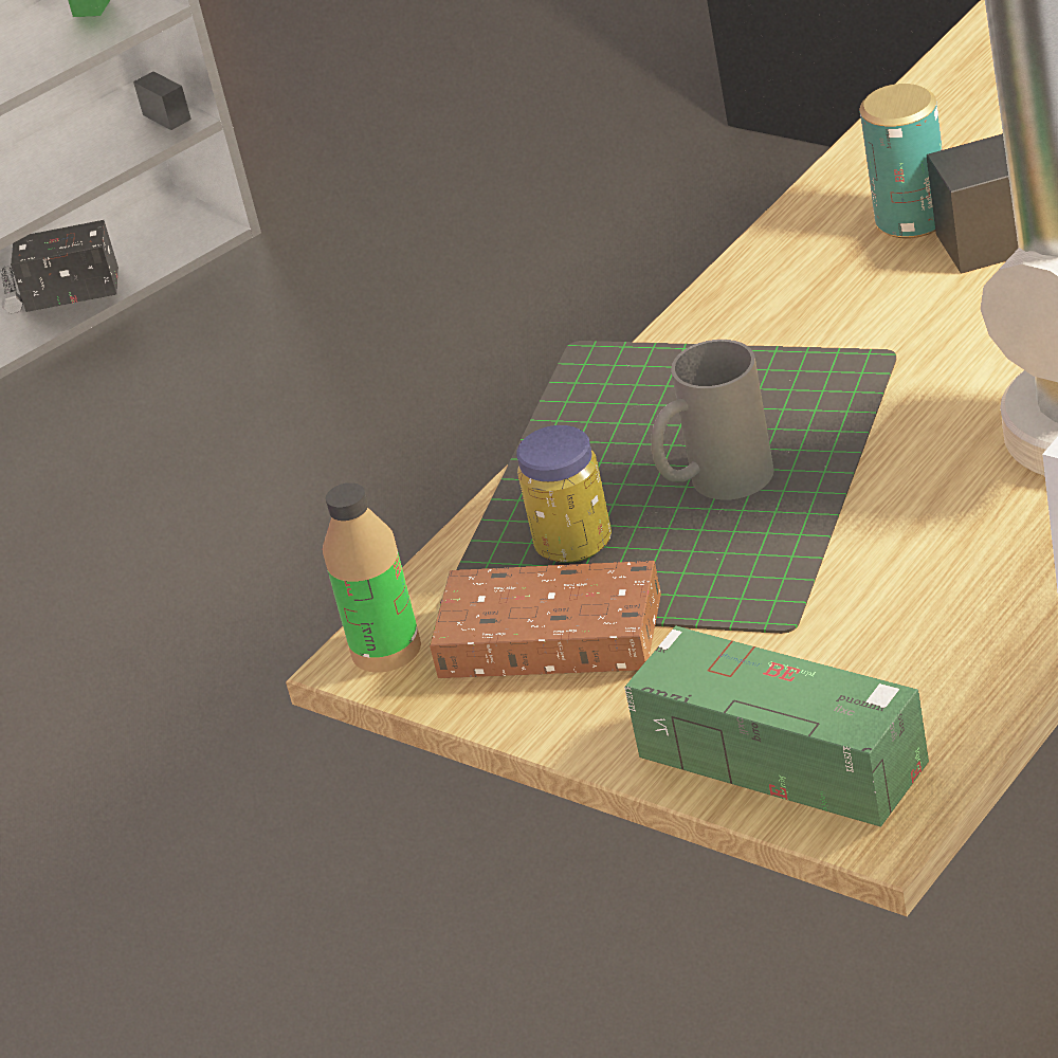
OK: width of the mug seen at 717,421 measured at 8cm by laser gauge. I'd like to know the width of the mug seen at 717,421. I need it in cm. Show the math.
True span = 8.0 cm (your figure)
There's nothing to calculate: the width is 8.0 cm.
